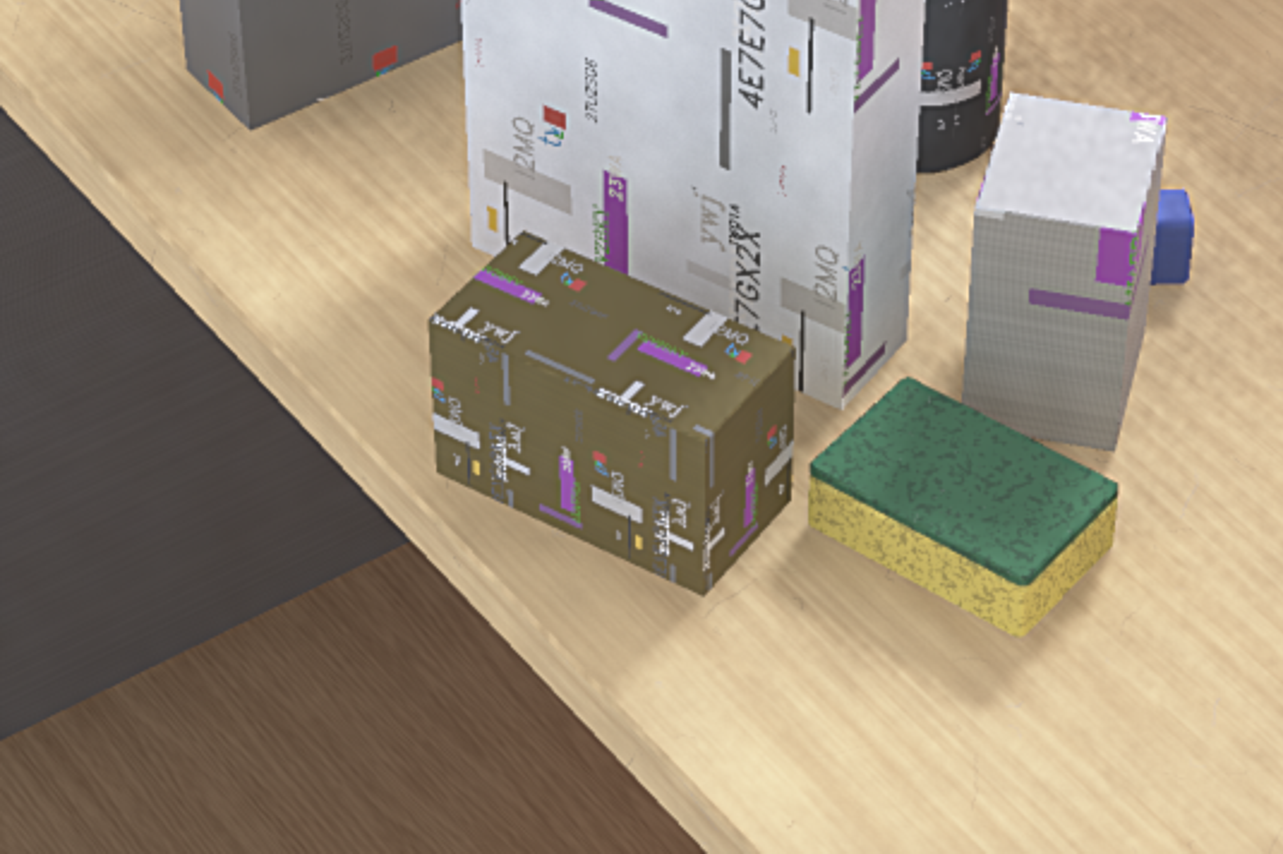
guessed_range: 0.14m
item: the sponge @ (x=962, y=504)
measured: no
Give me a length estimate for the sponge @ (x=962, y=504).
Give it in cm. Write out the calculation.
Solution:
Depth ~ 155.9 cm
Endpoints: (835, 441), (1087, 570)
Apparent size = sqrt((1087 - 835)**2 + (570 - 441)**2) = 283 px
Focal length ~ 3900 px
True size = depth * apparent size / focal length = 155.9 * 283 / 3900 = 11.3 cm
